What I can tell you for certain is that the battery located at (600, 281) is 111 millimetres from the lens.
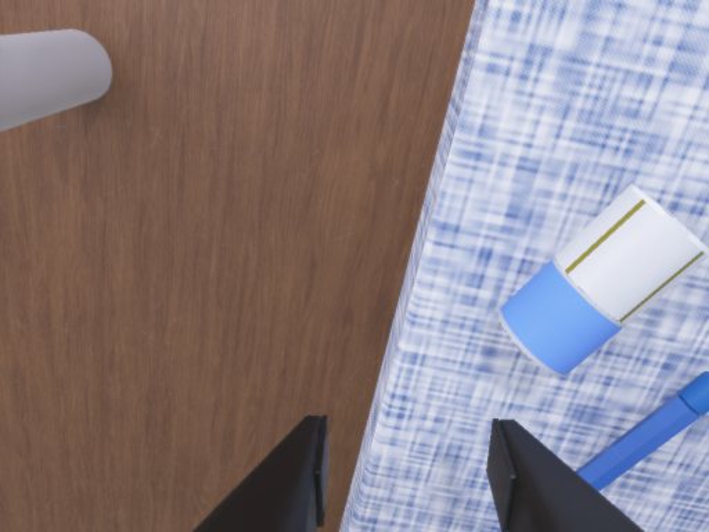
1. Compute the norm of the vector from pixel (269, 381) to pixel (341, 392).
About 98 millimetres
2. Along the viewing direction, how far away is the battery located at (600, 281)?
111 millimetres
